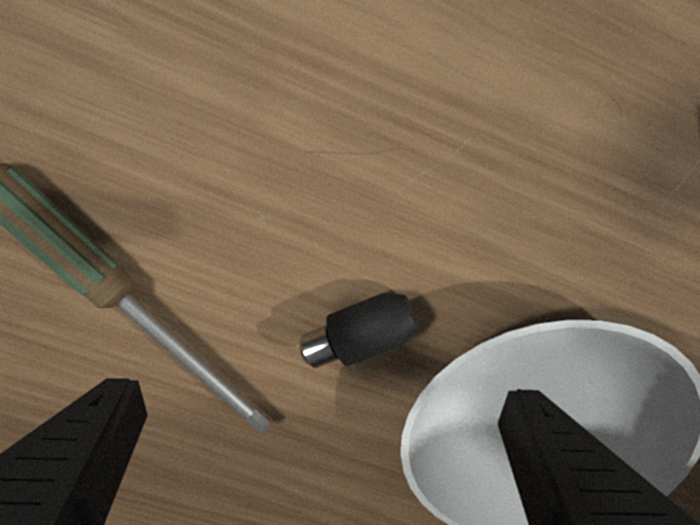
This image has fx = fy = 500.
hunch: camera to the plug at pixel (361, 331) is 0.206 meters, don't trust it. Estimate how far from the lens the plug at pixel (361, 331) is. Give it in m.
It's about 0.173 meters away.
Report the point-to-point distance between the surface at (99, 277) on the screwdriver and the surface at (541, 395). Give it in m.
About 0.144 meters, straight-line.
